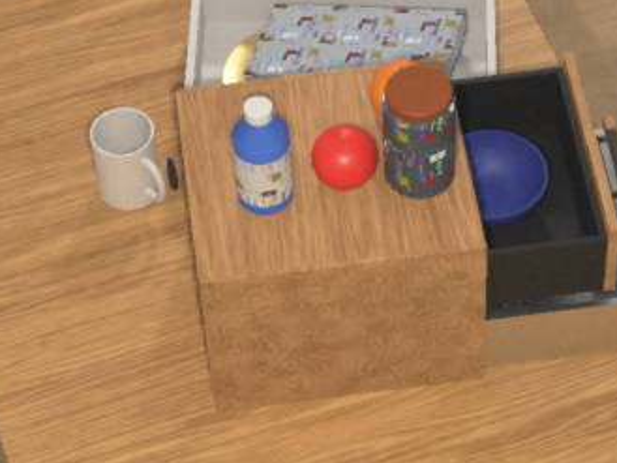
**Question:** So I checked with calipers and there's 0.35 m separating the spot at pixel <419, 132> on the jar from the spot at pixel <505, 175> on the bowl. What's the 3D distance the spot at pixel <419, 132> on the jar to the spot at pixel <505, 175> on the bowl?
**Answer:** The distance from the spot at pixel <419, 132> on the jar to the spot at pixel <505, 175> on the bowl is 0.35 m.

